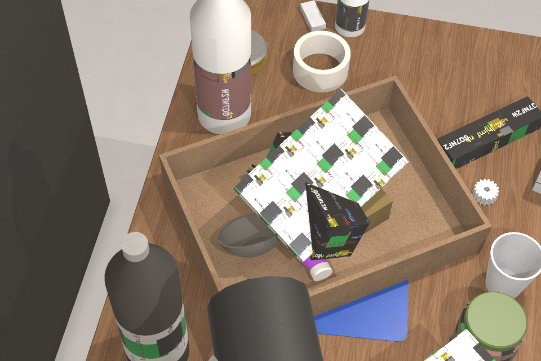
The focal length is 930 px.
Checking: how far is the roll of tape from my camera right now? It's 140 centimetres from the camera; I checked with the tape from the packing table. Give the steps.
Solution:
Distance = 140.0 cm (as stated)
There's nothing to calculate: the depth is 140.0 cm.
